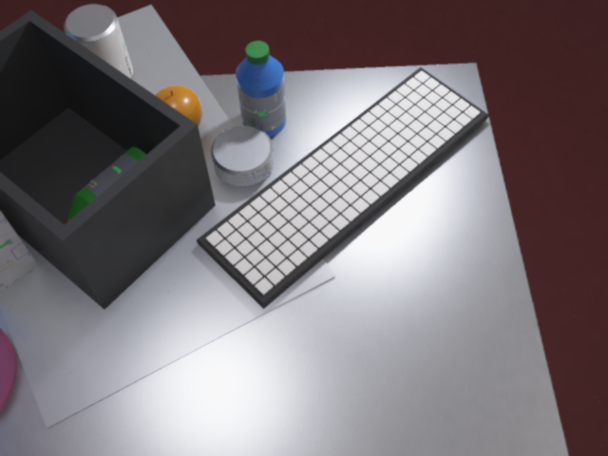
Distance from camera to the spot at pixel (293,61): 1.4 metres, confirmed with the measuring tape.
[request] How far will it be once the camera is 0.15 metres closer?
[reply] 1.25 metres
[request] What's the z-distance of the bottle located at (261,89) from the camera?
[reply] about 0.676 metres
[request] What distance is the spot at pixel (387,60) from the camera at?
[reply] about 1.397 metres
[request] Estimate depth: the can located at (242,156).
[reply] about 0.691 metres
